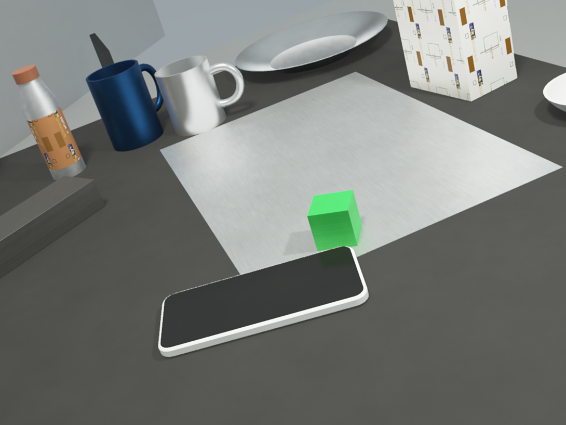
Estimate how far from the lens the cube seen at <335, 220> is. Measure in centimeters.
about 59.3 centimeters
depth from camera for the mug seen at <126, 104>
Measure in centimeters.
about 93.9 centimeters
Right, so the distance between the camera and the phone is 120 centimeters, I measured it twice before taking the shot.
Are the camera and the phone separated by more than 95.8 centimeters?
yes
